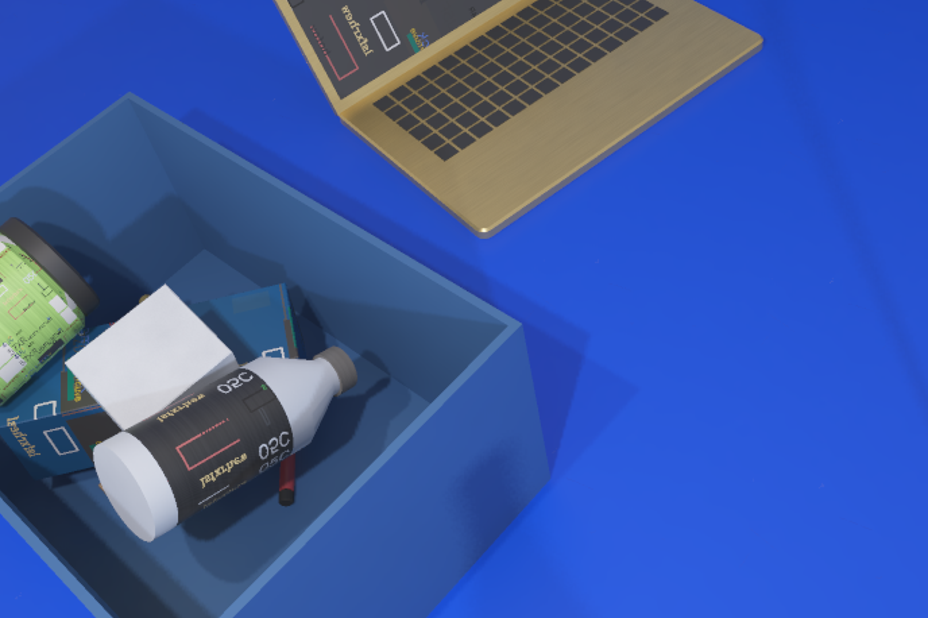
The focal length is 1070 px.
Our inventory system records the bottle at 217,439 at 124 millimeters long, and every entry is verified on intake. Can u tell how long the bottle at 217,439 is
From what you told me, 124 millimeters.
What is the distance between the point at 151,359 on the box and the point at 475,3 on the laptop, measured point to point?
Straight line: 393 millimeters.
